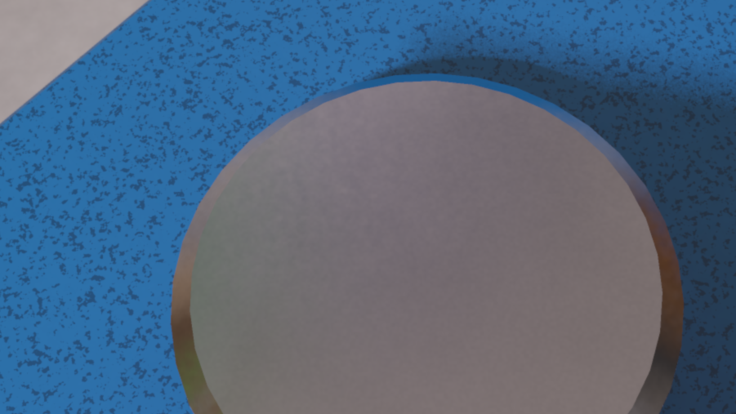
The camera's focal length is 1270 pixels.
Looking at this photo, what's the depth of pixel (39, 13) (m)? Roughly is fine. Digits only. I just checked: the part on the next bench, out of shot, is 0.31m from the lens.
1.34
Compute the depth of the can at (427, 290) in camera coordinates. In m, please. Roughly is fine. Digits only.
0.21
